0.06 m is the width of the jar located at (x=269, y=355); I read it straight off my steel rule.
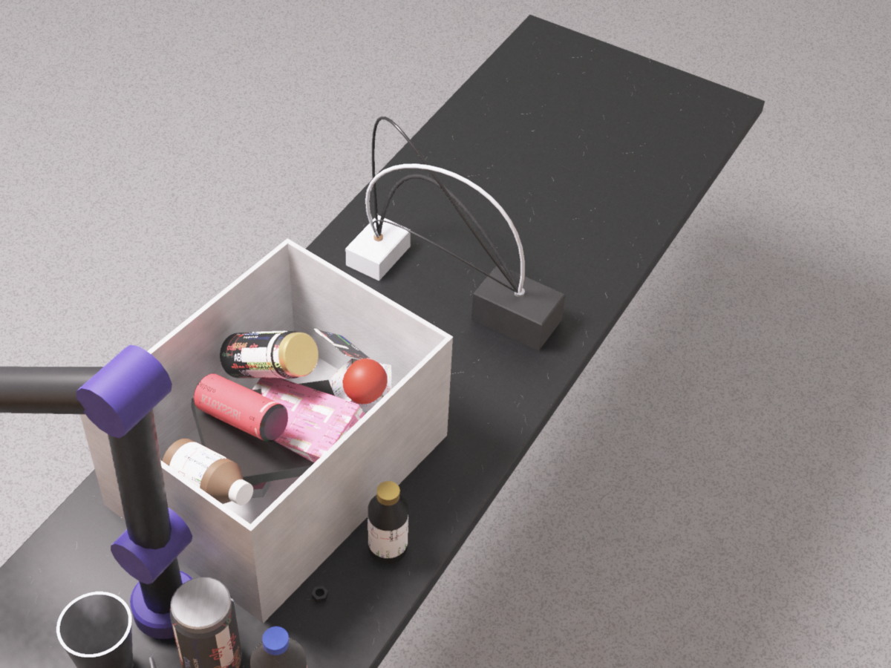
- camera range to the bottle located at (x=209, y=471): 1.63 m
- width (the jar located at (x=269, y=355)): 0.06 m
